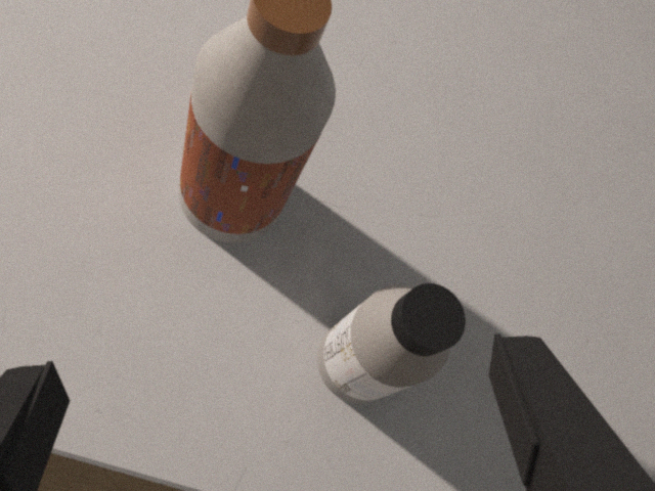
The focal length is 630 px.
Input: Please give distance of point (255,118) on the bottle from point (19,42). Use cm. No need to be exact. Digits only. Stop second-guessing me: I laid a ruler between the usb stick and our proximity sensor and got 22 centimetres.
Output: 21
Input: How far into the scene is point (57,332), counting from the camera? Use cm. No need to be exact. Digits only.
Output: 33
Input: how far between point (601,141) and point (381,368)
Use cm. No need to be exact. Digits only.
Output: 30
